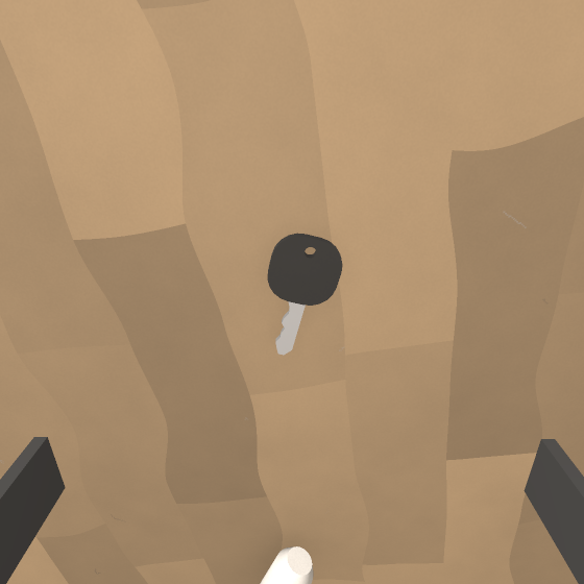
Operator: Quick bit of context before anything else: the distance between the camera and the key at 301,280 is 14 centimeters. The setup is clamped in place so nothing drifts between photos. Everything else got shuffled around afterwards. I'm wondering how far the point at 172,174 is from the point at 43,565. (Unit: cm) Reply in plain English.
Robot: Straight line: 22.6 cm.
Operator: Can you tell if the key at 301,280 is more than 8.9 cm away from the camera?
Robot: yes
